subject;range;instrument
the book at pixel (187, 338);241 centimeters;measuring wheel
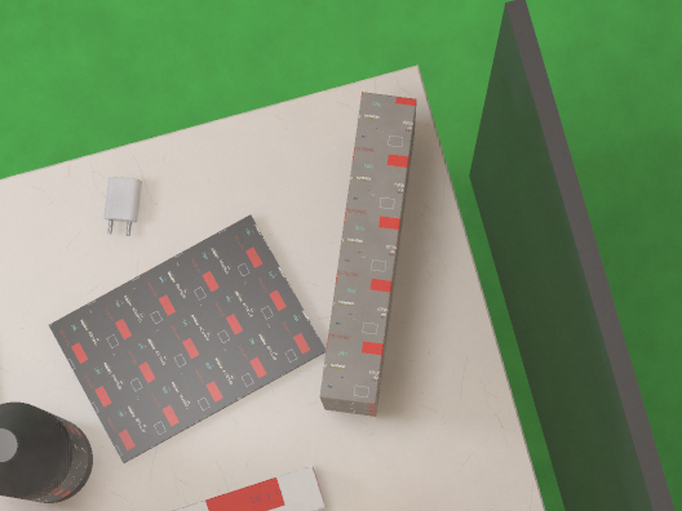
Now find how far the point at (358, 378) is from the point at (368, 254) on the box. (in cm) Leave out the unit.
12

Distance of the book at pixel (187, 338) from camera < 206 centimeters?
no

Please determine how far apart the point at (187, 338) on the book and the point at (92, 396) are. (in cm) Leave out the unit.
11

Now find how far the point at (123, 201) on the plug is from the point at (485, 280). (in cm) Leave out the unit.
102

